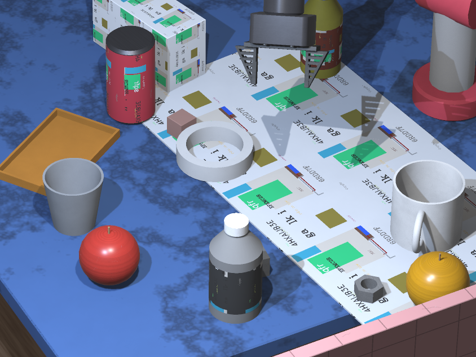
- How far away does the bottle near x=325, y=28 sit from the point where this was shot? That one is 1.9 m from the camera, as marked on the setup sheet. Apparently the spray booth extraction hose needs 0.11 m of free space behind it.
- Depth: 1.9 m.
